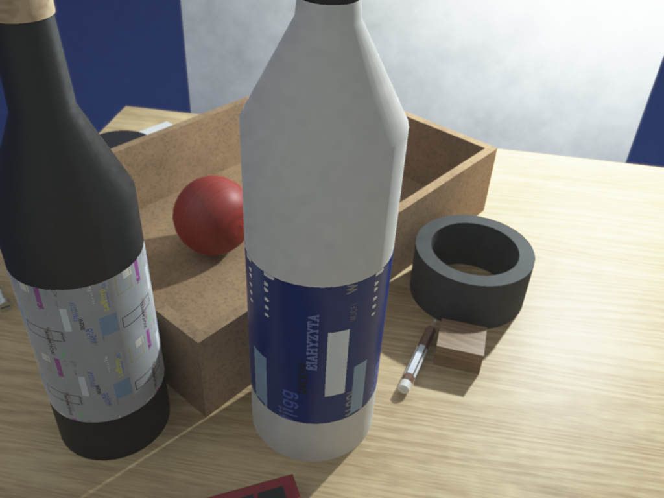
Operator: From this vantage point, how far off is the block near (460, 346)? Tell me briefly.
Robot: Around 51.3 centimetres.
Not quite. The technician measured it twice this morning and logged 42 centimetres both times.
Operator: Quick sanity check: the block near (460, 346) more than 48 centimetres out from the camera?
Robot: No.
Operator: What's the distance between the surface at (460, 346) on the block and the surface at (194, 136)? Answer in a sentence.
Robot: I get 29.2 centimetres.
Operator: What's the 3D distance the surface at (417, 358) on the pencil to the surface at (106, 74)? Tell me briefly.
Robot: 210.7 centimetres
